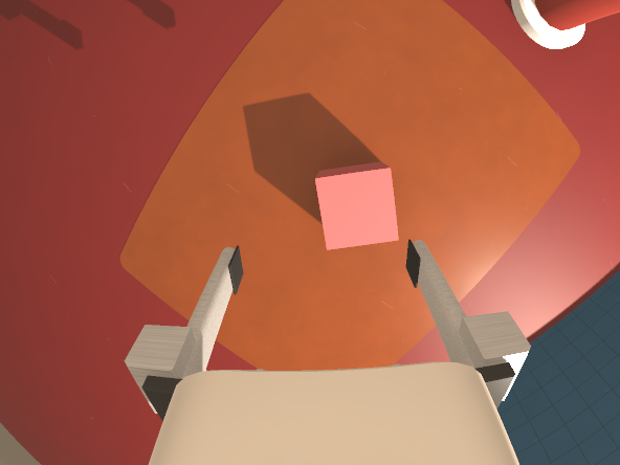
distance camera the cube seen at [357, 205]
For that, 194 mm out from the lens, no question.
194 mm.

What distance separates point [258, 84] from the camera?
220 mm.

